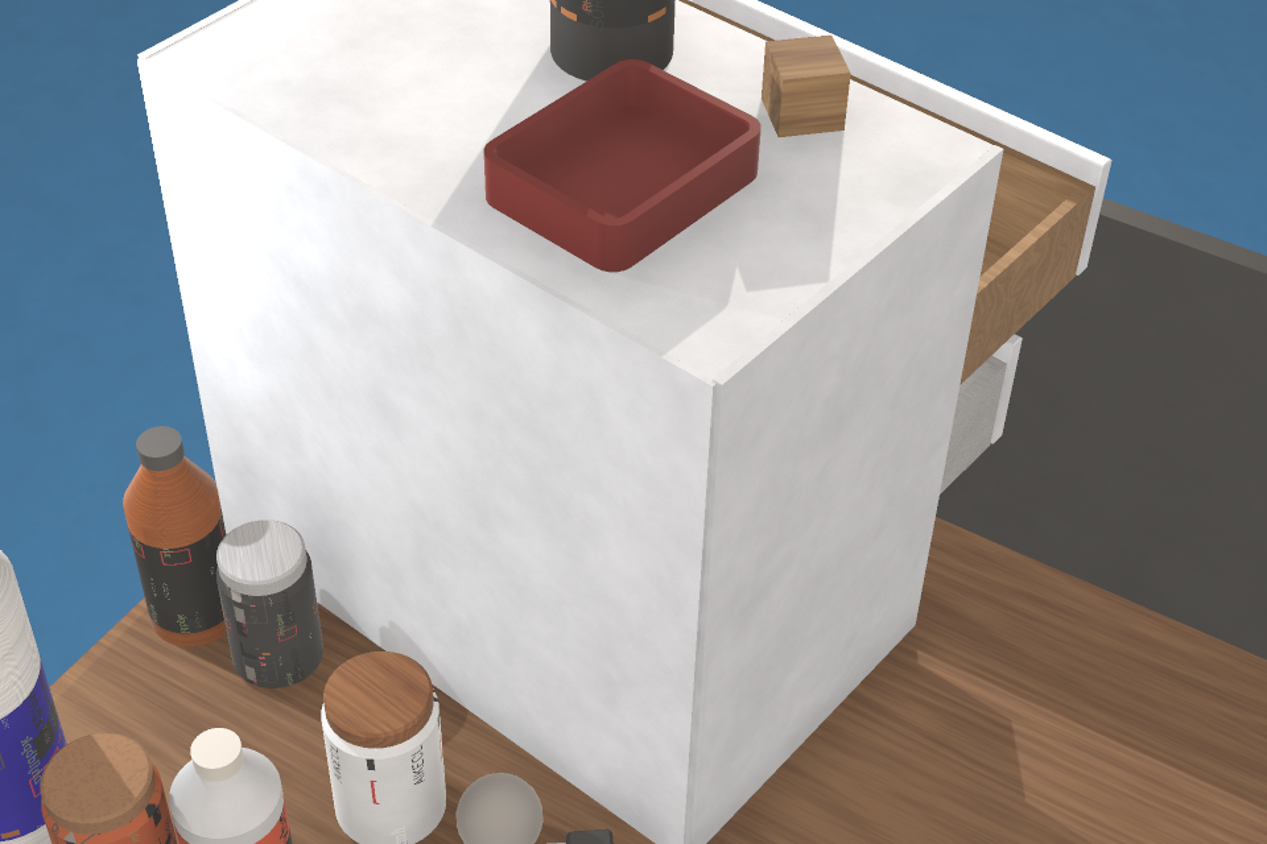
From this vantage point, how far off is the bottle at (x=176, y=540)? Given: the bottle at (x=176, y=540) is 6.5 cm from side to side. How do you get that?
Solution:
True span ≈ 6.5 cm (as stated)
Endpoints: (132, 545), (223, 527)
Span in the image = √((223 - 132)² + (545 - 527)²) = 93 px
Focal length ≈ 1950 px
Depth = focal length × true span / span in the image = 1950 × 6.5 / 93 = 136.3 cm
